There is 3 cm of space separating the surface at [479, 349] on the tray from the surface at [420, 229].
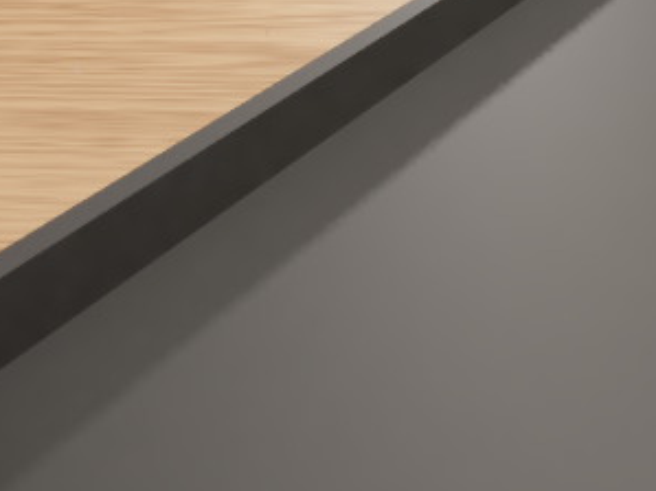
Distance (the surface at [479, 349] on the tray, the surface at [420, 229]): 3 cm
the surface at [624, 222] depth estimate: 15 cm
